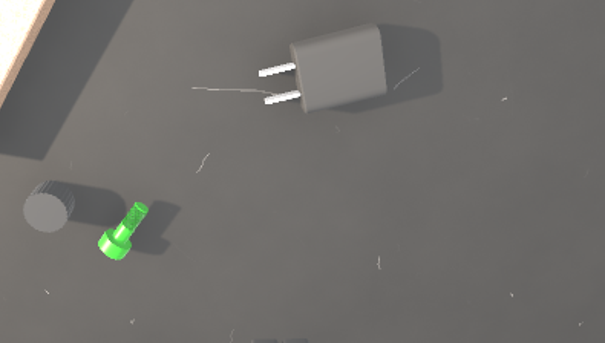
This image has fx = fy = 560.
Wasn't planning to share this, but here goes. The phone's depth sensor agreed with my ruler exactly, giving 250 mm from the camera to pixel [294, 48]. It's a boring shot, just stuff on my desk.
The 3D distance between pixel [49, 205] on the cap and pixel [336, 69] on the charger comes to 148 mm.
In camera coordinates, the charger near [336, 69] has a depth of 253 mm.
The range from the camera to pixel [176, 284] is 300 mm.
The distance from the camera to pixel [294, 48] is 250 mm.
